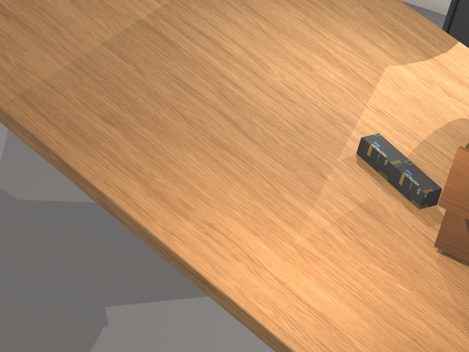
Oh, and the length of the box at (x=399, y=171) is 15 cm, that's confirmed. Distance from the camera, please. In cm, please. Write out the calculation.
Actual size ~ 15.0 cm (given)
Edges: (361, 138), (436, 204)
Size in pixels = sqrt((436 - 361)**2 + (204 - 138)**2) = 100 px
Focal length ~ 2450 px
Distance from the camera = focal length * actual size / size in pixels = 2450 * 15.0 / 100 = 367.5 cm
